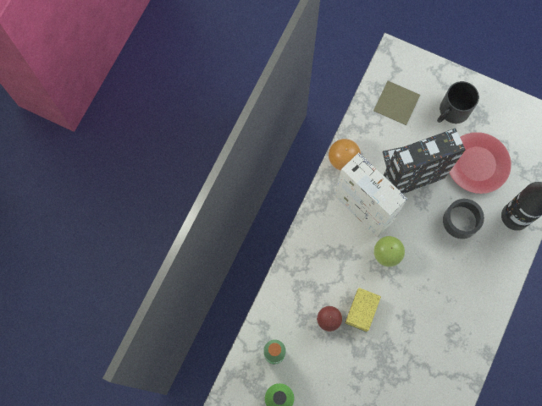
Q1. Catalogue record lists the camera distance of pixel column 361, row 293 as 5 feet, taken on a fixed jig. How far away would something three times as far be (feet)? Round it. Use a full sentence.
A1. That comes to 15 feet.

